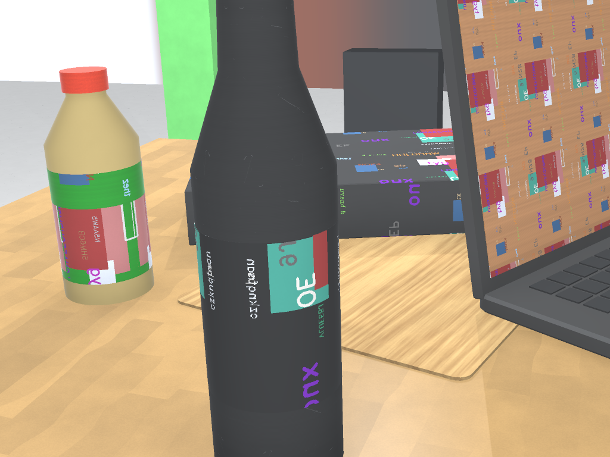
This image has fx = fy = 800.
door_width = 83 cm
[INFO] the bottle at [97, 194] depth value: 51.2 cm
